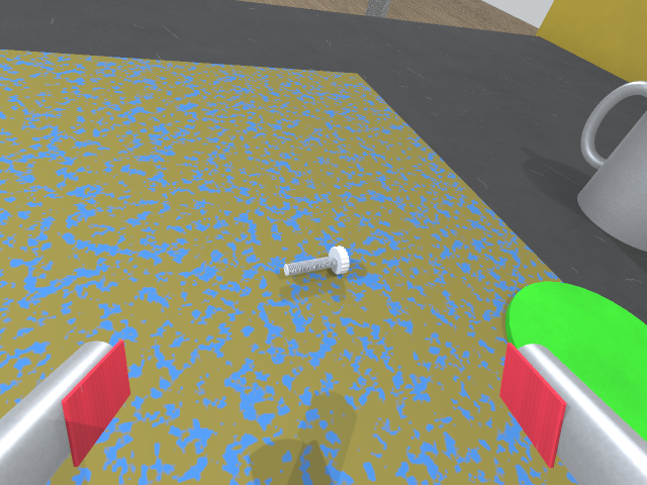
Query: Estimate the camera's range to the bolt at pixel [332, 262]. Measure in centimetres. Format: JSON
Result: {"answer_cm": 20.2}
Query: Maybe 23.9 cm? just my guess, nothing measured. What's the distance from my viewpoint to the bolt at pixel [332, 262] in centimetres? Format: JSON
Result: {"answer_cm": 20.2}
